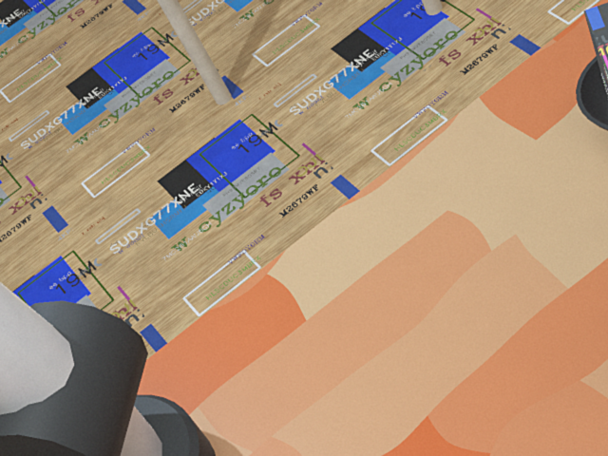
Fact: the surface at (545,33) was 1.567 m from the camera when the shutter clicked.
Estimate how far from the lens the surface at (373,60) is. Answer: Depth: 1.644 m.
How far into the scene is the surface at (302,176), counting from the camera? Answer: That's 1.561 m.
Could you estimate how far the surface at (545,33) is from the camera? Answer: That's 1.567 m.
